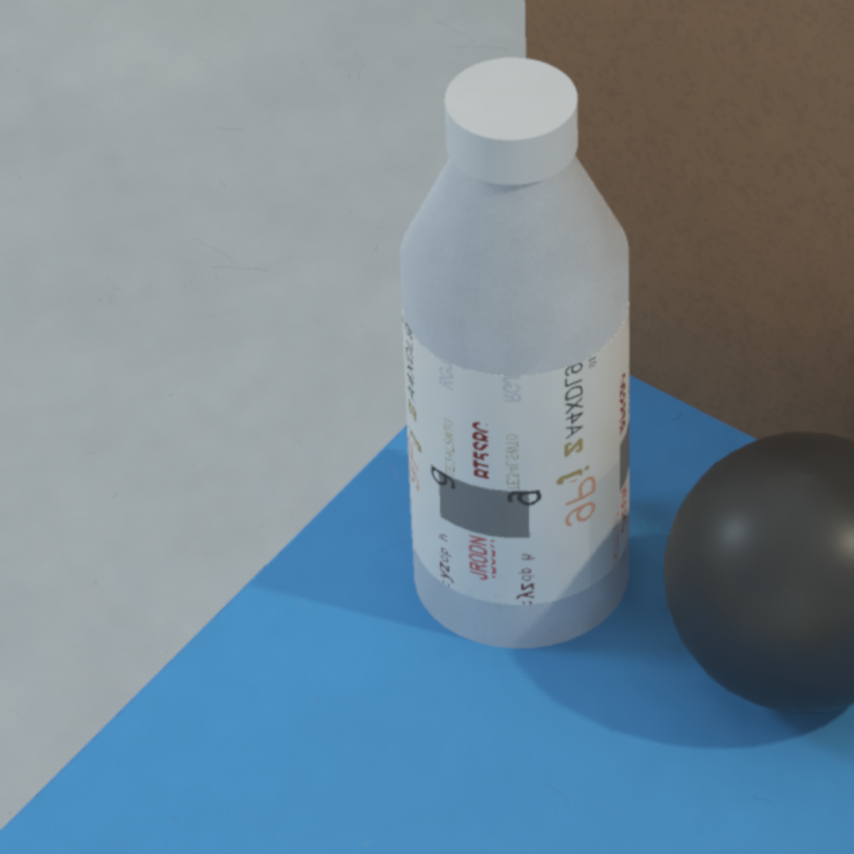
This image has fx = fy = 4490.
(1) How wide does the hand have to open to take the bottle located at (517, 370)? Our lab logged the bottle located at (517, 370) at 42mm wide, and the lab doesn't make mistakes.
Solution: 42mm
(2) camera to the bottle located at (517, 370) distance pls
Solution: 826mm
